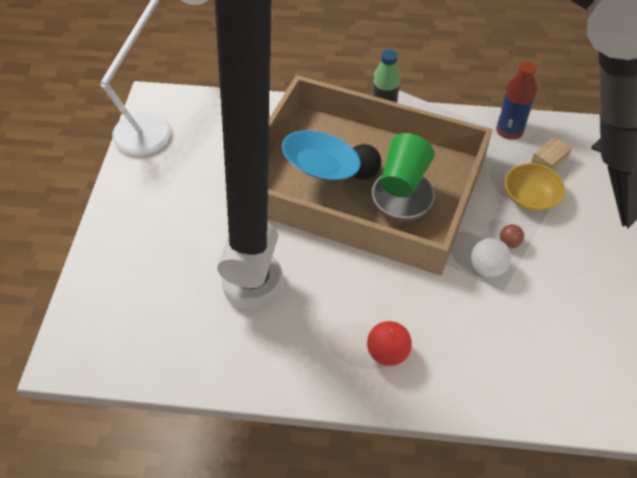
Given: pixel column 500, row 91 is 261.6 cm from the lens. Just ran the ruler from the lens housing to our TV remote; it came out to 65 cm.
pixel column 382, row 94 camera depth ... 139.1 cm
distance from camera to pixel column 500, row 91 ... 261.6 cm
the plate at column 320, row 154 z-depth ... 132.7 cm
